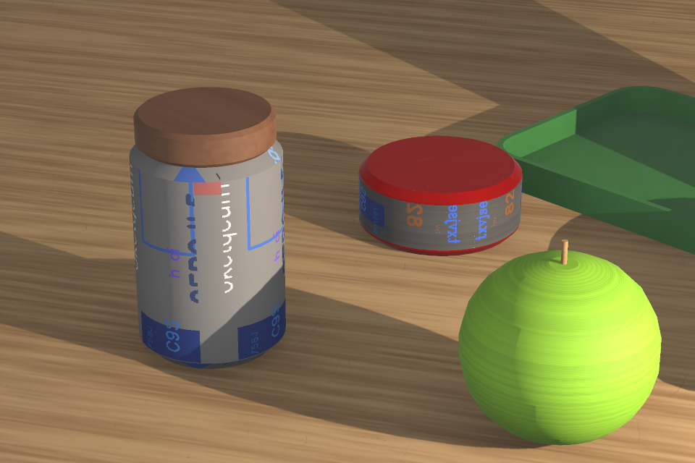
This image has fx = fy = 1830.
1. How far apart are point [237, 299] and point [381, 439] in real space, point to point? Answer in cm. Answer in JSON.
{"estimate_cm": 9.3}
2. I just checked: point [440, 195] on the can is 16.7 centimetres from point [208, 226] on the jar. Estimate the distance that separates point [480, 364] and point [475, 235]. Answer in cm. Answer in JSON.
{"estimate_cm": 19.3}
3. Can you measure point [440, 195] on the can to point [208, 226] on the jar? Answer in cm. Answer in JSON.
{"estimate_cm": 16.7}
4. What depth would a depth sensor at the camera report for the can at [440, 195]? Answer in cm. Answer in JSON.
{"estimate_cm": 91.7}
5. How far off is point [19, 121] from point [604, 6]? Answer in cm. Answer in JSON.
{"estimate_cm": 44.1}
